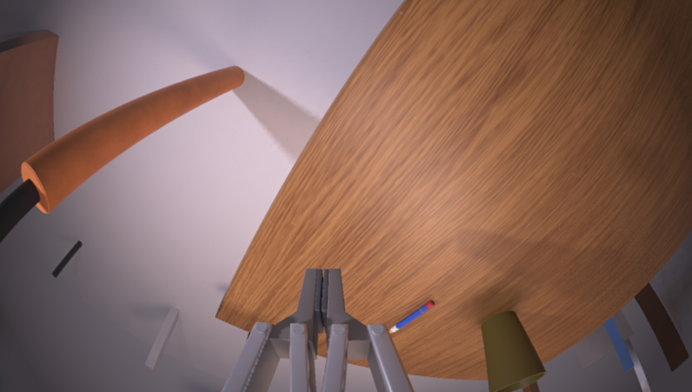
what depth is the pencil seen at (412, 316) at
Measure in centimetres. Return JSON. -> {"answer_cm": 26.9}
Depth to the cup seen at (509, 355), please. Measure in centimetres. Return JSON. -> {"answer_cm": 22.7}
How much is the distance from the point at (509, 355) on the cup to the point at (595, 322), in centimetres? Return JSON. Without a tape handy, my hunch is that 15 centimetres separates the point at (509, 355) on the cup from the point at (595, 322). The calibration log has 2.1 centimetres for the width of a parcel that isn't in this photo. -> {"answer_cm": 44.7}
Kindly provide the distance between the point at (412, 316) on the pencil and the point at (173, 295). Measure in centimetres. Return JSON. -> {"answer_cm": 226.7}
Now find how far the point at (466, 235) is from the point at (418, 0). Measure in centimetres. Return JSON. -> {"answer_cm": 18.2}
